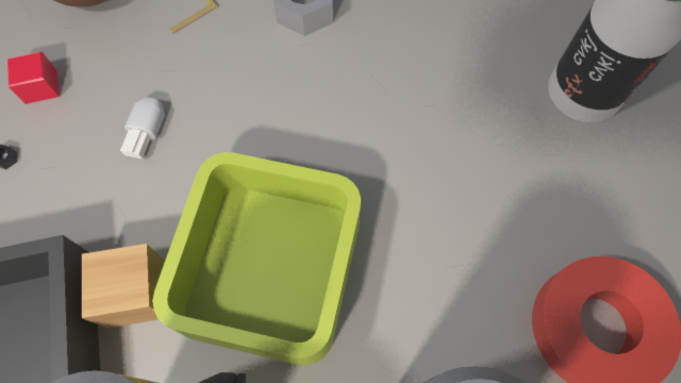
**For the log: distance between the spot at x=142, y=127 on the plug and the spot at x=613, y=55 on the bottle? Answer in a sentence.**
They're about 27 cm apart.

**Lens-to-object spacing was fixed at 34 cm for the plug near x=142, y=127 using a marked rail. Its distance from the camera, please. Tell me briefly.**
34 cm from the camera.

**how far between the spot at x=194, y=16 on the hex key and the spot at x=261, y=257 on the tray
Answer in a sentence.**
I get 18 cm.

